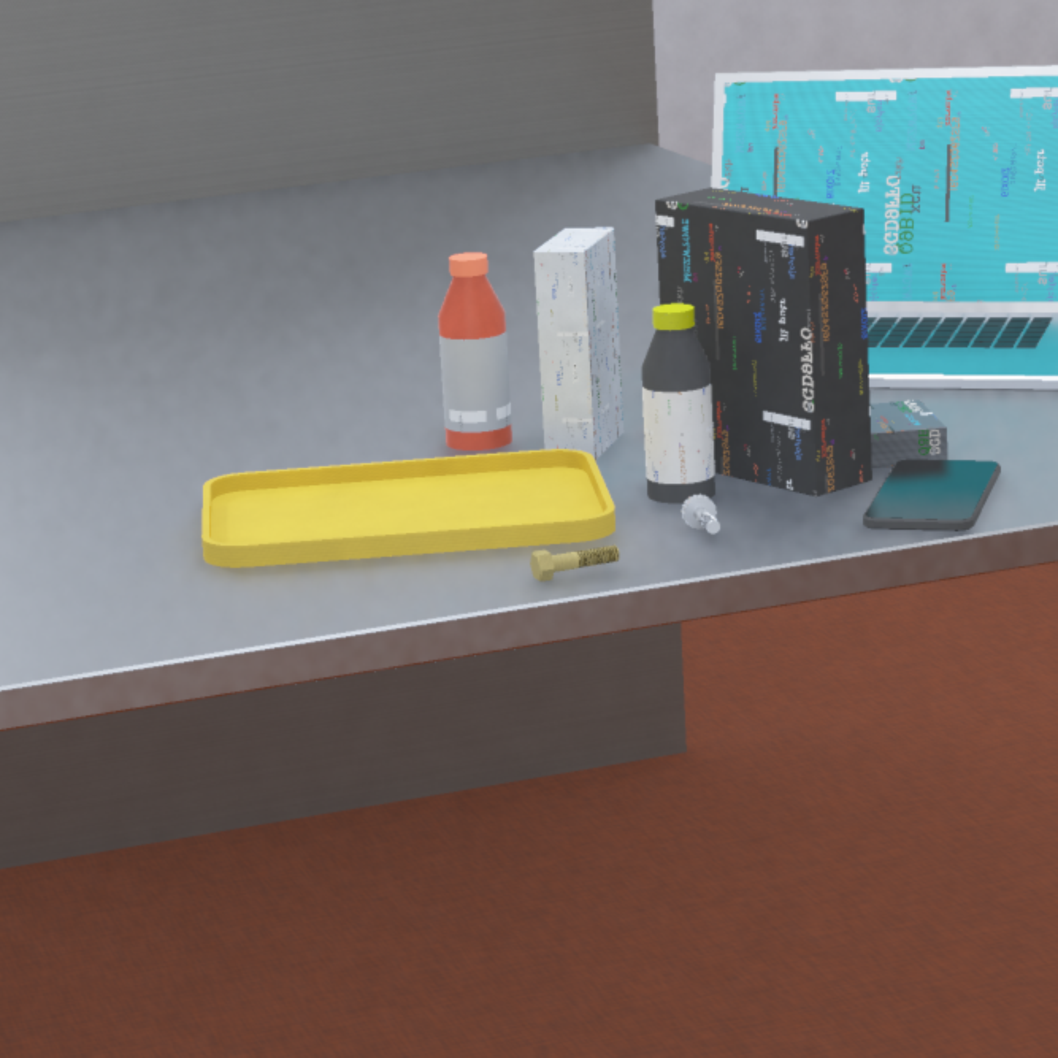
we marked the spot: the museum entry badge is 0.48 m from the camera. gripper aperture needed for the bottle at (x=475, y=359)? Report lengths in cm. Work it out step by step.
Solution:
Depth ≈ 257.5 cm
Edges: (441, 353), (506, 349)
Apparent span = √((506 − 441)² + (353 − 349)²) = 65 px
Focal length ≈ 3260 px
True span = depth × apparent span / focal length = 257.5 × 65 / 3260 = 5.1 cm
